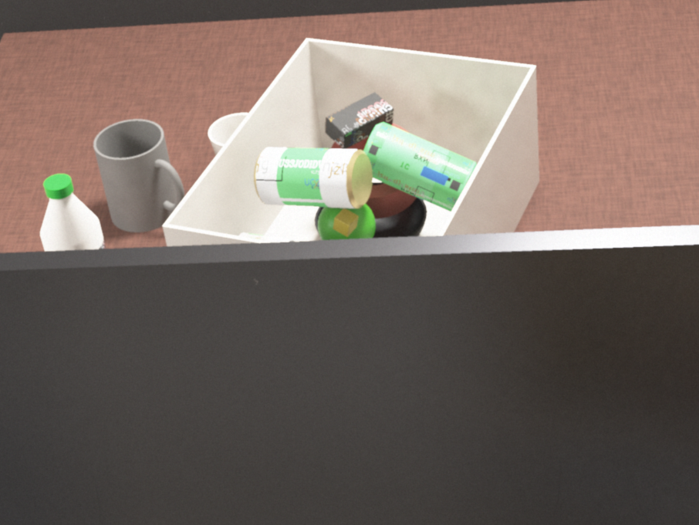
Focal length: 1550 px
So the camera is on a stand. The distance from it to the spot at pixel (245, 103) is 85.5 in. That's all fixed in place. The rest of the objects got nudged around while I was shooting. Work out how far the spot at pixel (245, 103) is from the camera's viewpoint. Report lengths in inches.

The answer is 85.5 in.

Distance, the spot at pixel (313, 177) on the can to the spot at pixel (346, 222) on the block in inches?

2.5 in

